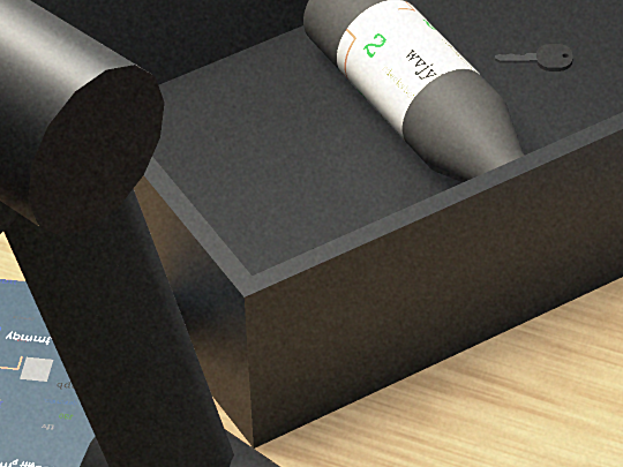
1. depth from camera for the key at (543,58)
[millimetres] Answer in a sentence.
The camera sees the key at (543,58) at a depth of 1844 millimetres.
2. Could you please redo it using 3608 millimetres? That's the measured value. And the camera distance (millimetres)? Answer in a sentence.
The key at (543,58) sits 3608 millimetres from the camera.
